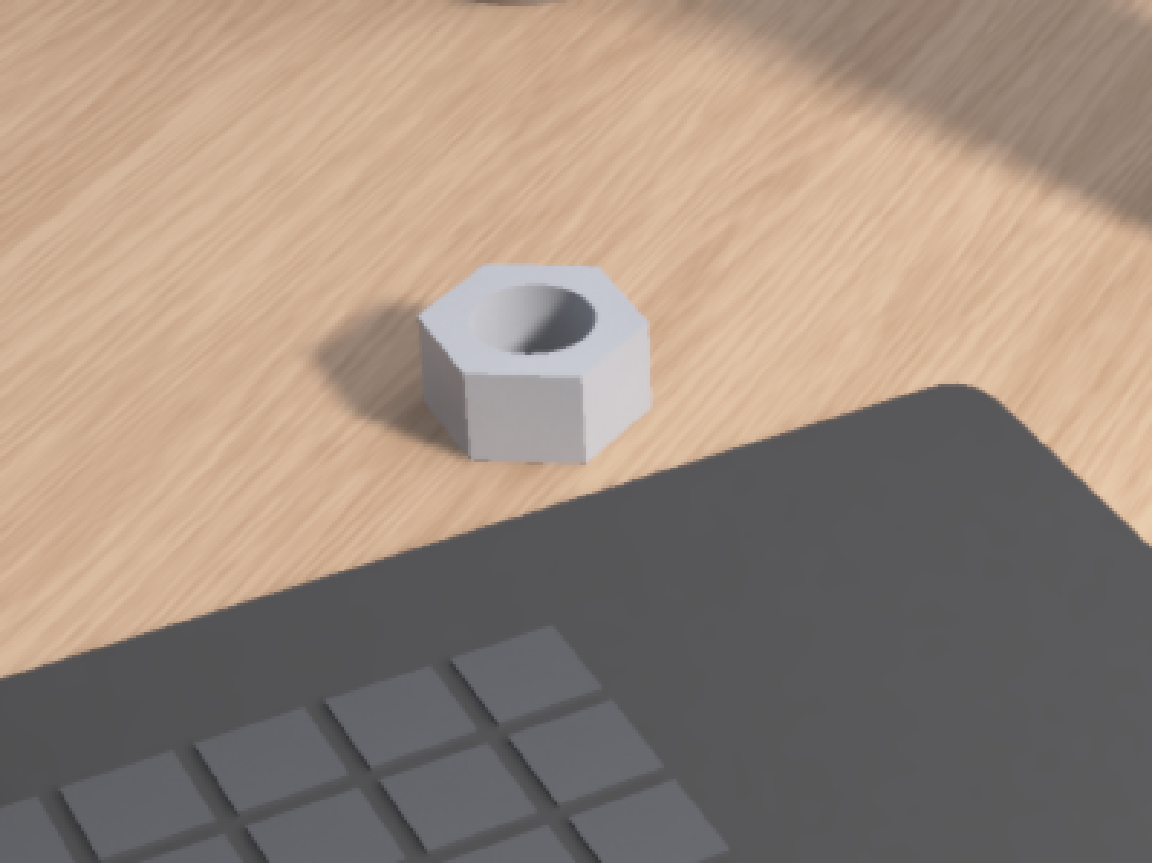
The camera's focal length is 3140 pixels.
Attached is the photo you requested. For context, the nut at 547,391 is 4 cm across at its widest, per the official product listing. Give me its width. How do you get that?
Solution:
Actual size ~ 4.0 cm (as stated)
So the width is 4.0 cm.
